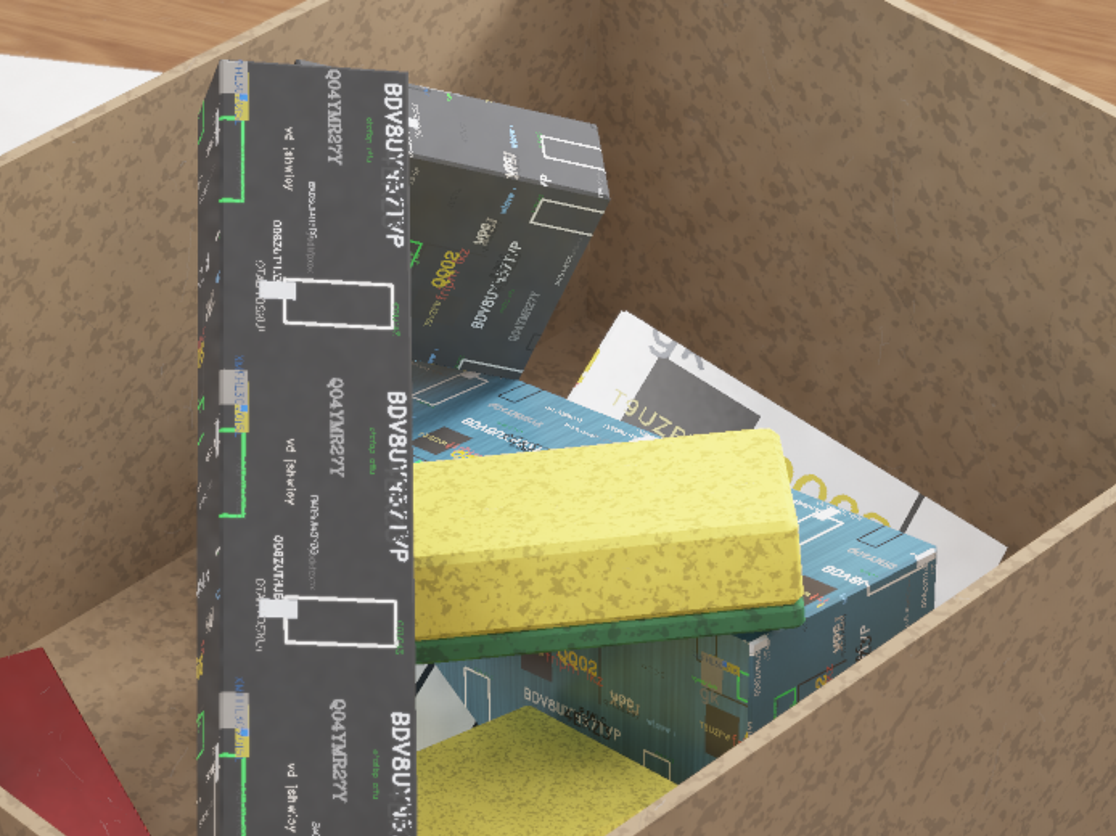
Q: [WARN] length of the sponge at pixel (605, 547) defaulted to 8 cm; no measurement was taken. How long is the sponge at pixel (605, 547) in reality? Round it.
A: 9 cm
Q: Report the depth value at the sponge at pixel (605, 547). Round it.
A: 99 cm
